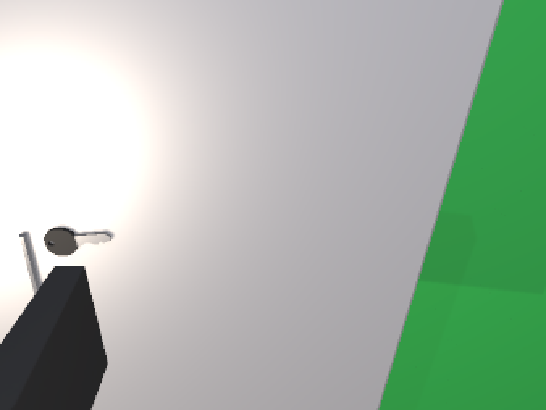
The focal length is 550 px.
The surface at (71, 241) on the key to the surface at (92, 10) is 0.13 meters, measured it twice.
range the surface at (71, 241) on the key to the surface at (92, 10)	0.13 meters.
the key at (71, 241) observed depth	0.315 meters.
